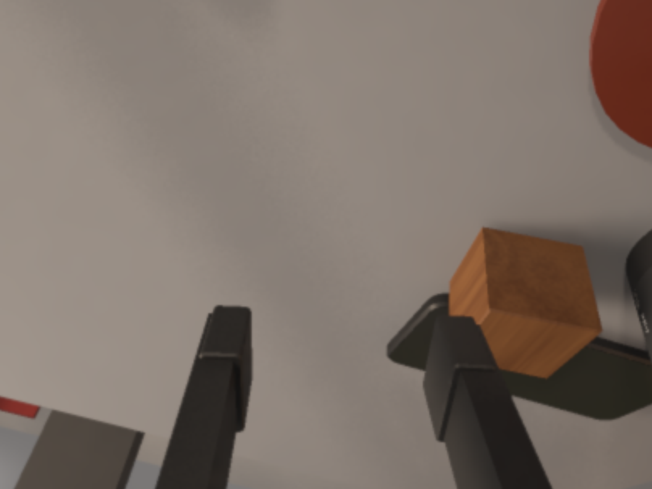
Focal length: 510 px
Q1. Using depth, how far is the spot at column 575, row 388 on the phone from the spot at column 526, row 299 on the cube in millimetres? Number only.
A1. 135

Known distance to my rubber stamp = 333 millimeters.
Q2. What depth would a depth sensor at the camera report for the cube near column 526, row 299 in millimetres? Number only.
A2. 197

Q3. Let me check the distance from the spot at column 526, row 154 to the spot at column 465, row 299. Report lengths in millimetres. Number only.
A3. 66

